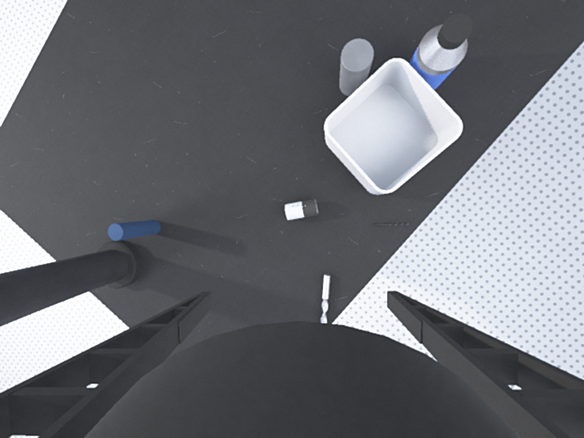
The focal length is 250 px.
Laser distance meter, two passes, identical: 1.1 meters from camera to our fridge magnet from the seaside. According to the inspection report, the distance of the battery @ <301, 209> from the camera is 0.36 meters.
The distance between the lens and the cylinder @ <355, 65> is 0.29 meters.
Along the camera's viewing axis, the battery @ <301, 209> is 0.36 meters out.
